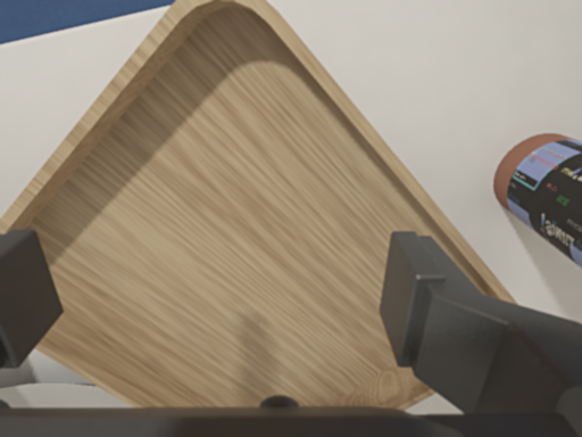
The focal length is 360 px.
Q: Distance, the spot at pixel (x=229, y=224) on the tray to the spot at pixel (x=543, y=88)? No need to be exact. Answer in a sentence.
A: Measured point to point, the spot at pixel (x=229, y=224) on the tray and the spot at pixel (x=543, y=88) are 7 inches apart.
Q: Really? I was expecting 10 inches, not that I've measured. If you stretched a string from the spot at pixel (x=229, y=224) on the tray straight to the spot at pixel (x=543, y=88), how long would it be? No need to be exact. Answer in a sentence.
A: The 3D distance between the spot at pixel (x=229, y=224) on the tray and the spot at pixel (x=543, y=88) comes to 7 inches.
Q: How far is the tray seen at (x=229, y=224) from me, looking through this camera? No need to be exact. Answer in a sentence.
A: The tray seen at (x=229, y=224) sits 8 inches from the camera.
